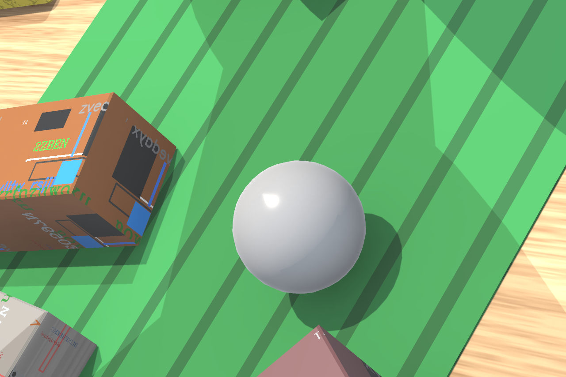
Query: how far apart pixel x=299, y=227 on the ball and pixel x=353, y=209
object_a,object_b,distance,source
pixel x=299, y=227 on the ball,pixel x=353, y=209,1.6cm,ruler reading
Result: 1.6cm
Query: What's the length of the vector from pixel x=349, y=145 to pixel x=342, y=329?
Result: around 6cm
